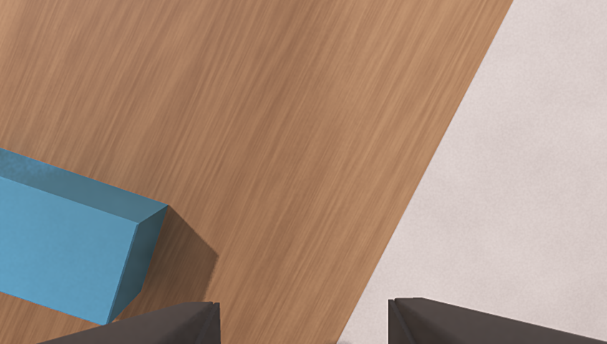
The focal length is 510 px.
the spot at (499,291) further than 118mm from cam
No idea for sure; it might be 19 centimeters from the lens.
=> Yes.
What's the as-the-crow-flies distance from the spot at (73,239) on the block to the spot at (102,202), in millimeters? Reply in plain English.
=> In the real scene, the spot at (73,239) on the block and the spot at (102,202) are separated by 12mm, point to point.
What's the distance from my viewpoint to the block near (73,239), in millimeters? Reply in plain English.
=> Along the camera's viewing axis, the block near (73,239) is 133mm out.
